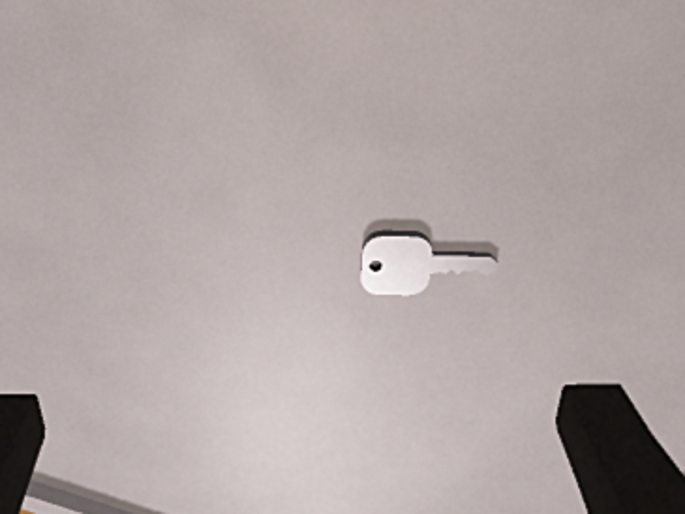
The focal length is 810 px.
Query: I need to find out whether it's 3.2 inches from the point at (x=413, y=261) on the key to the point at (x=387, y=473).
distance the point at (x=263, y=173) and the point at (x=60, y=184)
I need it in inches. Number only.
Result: 2.3
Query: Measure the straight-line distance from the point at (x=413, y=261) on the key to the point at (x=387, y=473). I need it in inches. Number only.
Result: 3.7
